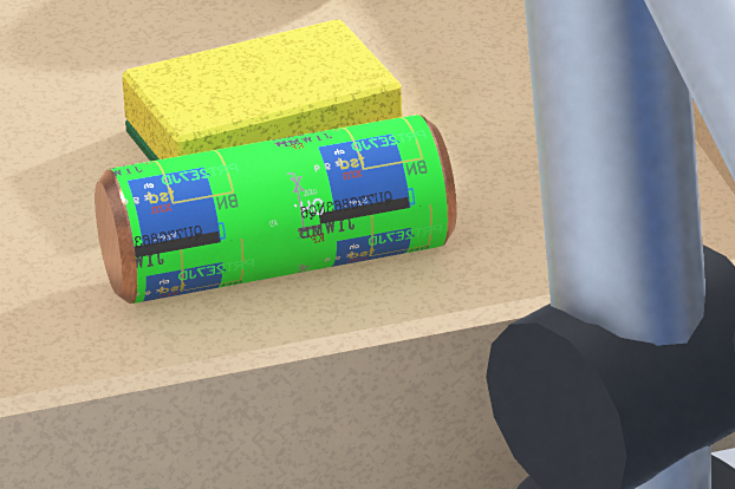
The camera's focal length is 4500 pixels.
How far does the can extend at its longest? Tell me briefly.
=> 0.14 m or so.
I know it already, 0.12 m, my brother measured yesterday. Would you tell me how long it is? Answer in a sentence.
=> That's given as 0.12 m.
